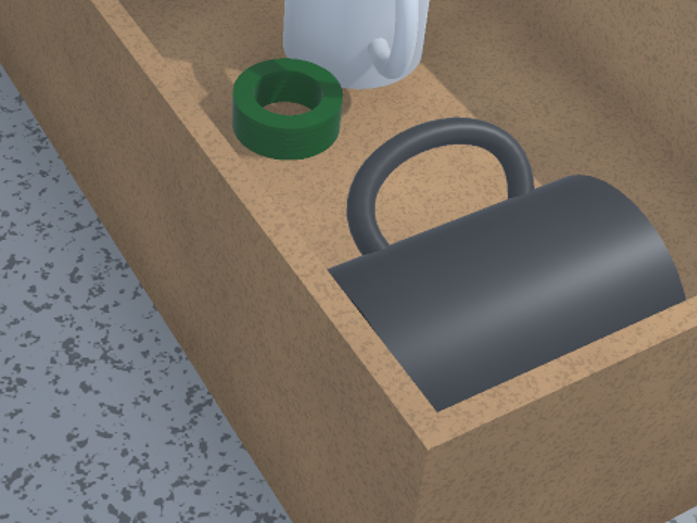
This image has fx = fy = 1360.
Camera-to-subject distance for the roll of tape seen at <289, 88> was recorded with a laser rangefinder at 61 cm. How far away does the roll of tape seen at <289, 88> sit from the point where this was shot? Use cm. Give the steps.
Depth = 61.0 cm (as stated)
Answer: 61.0 cm
